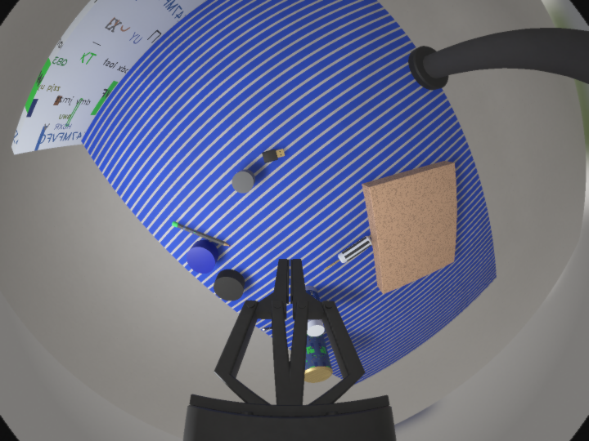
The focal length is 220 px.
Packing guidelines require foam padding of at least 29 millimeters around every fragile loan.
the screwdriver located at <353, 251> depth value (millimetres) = 385
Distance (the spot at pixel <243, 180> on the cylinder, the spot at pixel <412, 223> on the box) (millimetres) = 304
